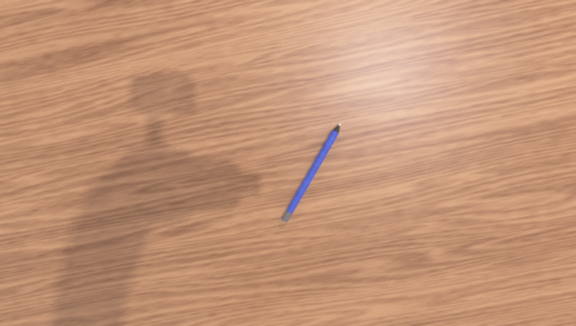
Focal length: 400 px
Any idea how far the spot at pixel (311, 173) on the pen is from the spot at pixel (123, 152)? 8.1 inches
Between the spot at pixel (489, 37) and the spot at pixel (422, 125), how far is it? 4.3 inches
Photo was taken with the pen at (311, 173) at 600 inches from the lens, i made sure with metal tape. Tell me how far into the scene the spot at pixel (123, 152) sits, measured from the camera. 17.1 inches
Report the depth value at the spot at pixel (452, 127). 16.7 inches
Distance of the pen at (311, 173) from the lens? I think there's been a mix-up: it looks like 16.9 inches, not 600 inches.
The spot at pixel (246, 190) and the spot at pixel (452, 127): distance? 9.2 inches
